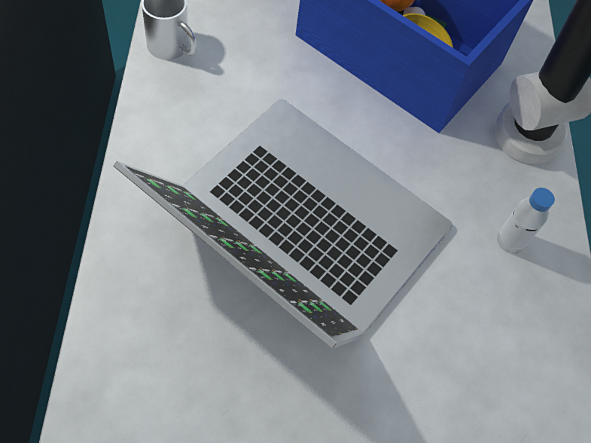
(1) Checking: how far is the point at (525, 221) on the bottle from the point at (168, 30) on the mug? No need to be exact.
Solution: 61 cm.
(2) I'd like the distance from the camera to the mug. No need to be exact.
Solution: 117 cm.
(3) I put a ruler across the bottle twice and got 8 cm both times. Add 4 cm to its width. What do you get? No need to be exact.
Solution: 12 cm.
